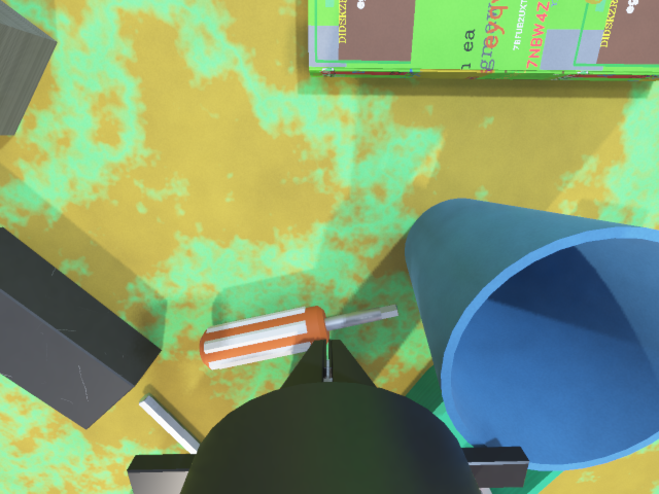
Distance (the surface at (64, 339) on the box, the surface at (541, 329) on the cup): 0.241 m
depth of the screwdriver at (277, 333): 0.191 m
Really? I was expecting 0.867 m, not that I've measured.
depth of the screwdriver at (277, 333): 0.191 m
